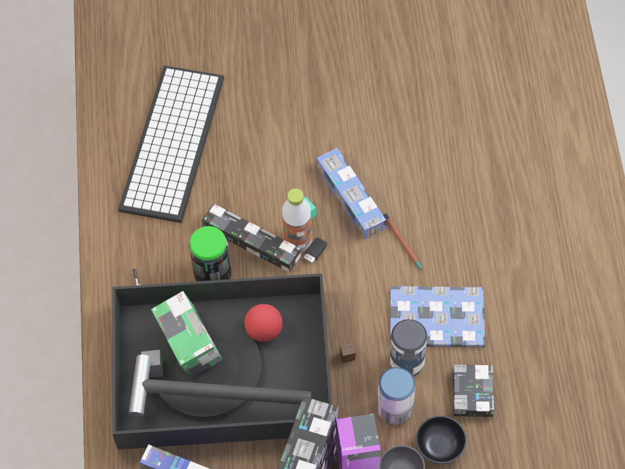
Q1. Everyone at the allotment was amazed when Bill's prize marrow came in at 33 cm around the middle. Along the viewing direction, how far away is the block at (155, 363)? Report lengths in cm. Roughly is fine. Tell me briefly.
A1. 290 cm, roughly.

